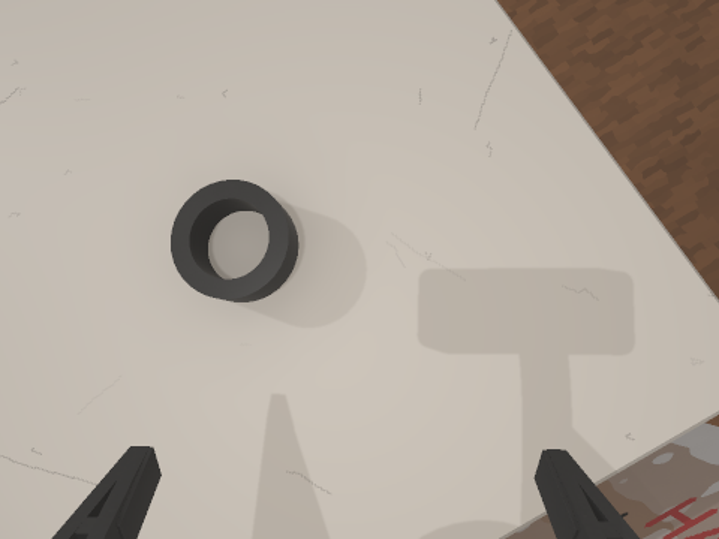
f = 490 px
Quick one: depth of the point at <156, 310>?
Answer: Approximately 0.205 meters
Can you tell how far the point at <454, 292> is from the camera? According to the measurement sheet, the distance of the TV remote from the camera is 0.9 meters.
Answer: Approximately 0.197 meters
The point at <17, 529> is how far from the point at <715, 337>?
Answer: Approximately 0.288 meters
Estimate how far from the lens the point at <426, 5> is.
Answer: Approximately 0.214 meters
